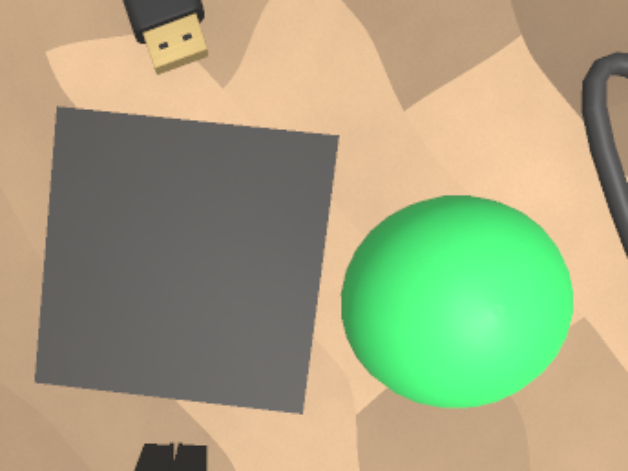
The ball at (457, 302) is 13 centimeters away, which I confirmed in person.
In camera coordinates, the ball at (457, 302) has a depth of 13 centimeters.
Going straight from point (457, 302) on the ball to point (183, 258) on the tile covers 8.2 centimeters.
